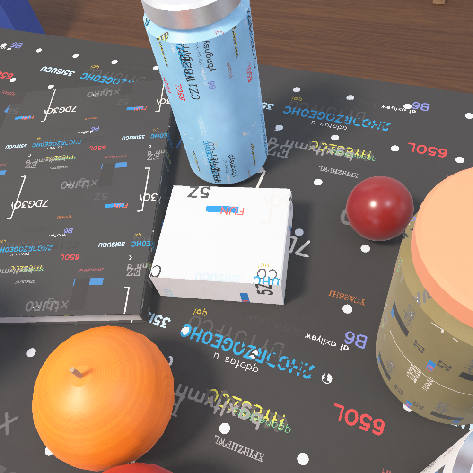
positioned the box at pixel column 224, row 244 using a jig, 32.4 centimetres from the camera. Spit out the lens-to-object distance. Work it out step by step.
Depth = 32.4 cm (your figure)
Answer: 32.4 cm
